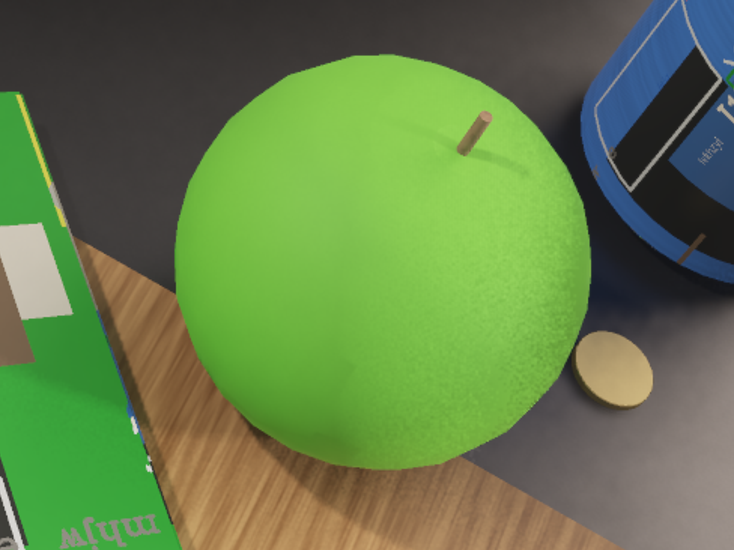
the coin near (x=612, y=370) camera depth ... 48.4 centimetres
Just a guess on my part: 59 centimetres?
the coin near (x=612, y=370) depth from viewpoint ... 48.4 centimetres
